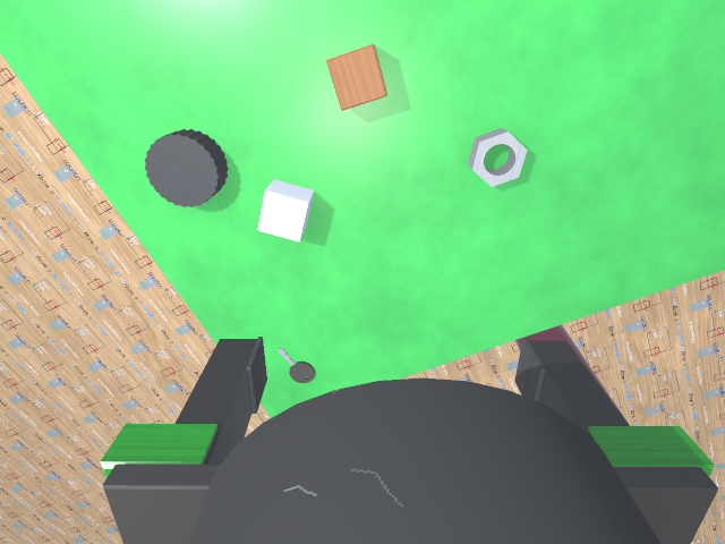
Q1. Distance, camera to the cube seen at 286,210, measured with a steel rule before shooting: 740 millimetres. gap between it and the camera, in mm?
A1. 740

